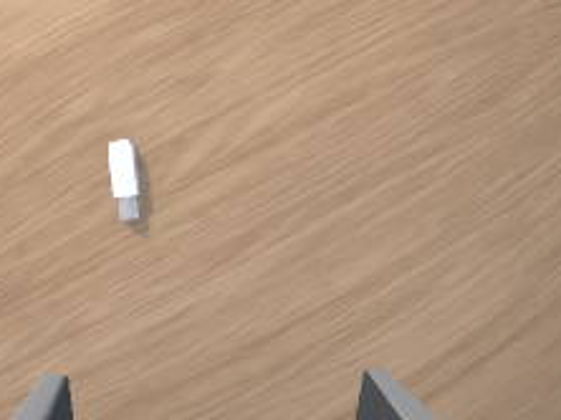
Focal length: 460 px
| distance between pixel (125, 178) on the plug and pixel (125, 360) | 13.5 cm. |
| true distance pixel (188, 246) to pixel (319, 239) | 9.1 cm. |
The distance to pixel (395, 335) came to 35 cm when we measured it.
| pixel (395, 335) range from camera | 35 cm. |
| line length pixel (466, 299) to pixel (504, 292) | 4 cm. |
